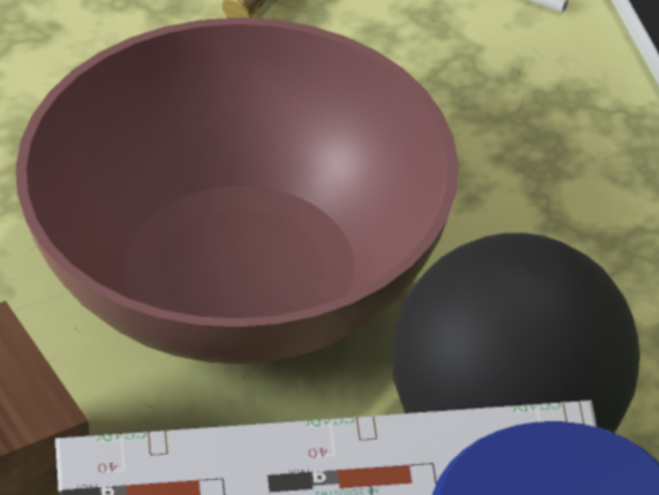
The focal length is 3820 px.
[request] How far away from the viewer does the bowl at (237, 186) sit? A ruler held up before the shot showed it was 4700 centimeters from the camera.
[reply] 4700 centimeters can't be right. It looks like about 111.1 centimeters.
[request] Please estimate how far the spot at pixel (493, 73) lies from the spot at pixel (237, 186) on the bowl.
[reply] 9.4 centimeters
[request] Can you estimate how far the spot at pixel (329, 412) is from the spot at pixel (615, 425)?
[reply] 8.6 centimeters
